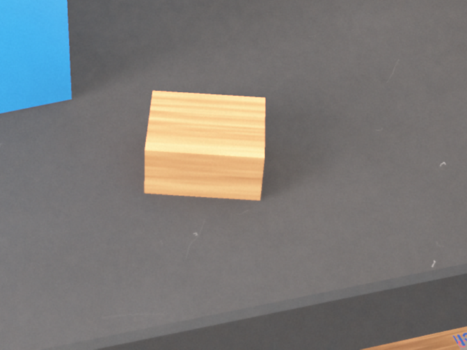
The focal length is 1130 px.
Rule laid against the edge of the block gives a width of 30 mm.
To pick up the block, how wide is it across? From what you told me, 30 mm.
